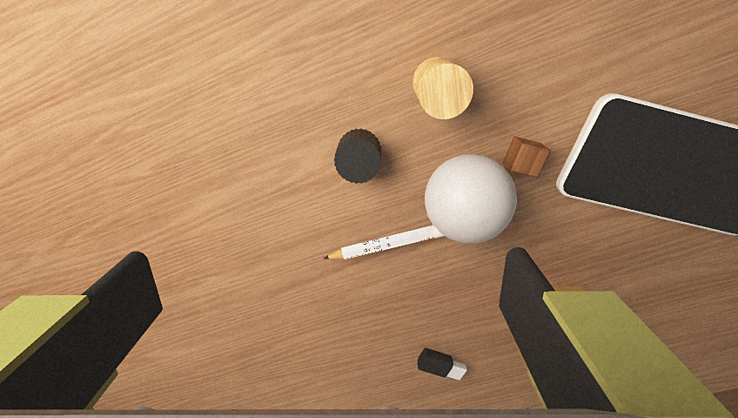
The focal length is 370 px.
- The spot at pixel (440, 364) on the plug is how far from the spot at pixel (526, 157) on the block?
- 196 mm.
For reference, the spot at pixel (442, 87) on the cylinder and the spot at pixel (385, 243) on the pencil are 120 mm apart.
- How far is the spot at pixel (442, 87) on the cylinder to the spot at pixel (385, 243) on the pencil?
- 120 mm.
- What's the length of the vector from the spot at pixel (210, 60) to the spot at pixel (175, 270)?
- 167 mm.
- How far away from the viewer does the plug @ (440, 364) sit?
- 318 mm.
